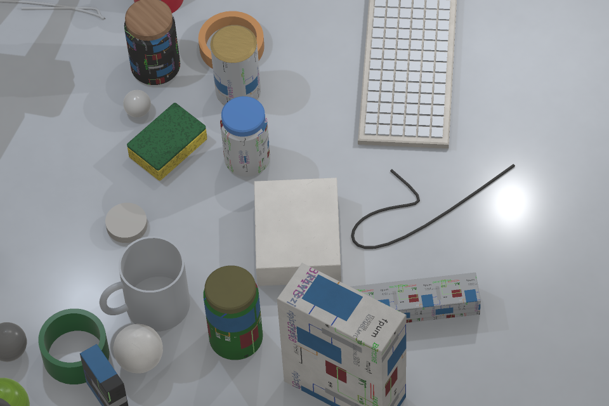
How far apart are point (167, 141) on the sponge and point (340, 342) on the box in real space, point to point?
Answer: About 0.51 metres.
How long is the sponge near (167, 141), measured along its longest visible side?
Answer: About 0.11 metres.
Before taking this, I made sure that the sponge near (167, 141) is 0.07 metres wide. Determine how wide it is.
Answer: 0.07 metres.
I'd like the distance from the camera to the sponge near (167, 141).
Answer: About 3.39 metres.
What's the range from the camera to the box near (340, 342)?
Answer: About 3.03 metres.
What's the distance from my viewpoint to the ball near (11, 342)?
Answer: About 3.21 metres.
